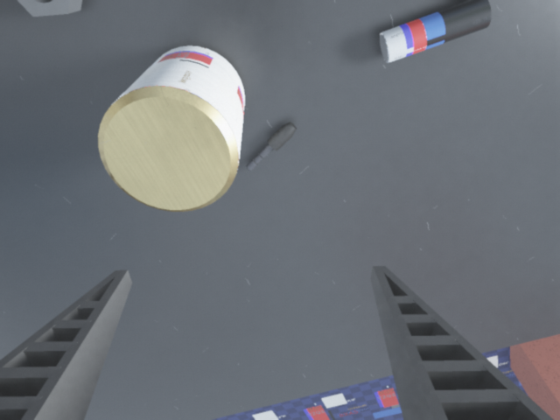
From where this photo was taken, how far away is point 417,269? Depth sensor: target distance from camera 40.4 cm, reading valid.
40.4 cm
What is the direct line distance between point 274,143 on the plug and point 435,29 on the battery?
~13.9 cm
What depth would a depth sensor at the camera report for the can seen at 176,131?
~18.8 cm
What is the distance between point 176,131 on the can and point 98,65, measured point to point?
~13.4 cm
